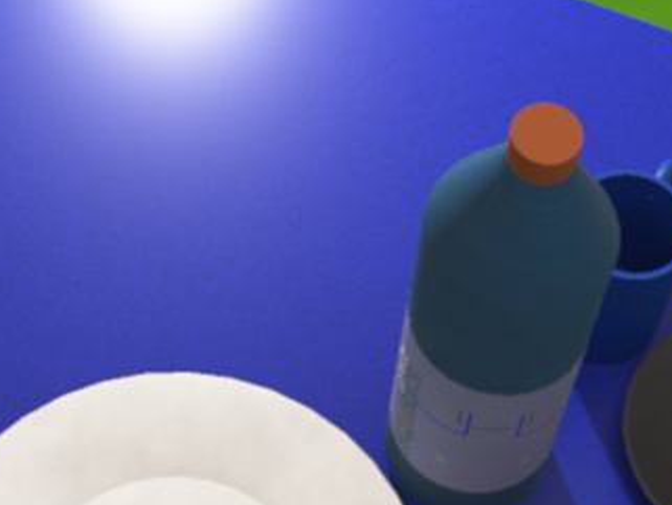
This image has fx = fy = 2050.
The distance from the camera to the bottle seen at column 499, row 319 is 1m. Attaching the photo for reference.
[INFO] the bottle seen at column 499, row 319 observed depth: 1m
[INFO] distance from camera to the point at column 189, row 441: 1.228m
